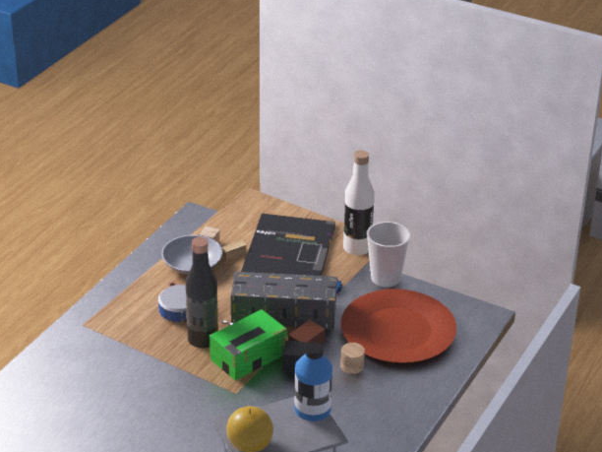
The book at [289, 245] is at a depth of 3.12 meters.
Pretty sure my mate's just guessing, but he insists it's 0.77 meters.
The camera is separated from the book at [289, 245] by 3.12 meters.
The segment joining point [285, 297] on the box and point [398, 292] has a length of 0.25 meters.
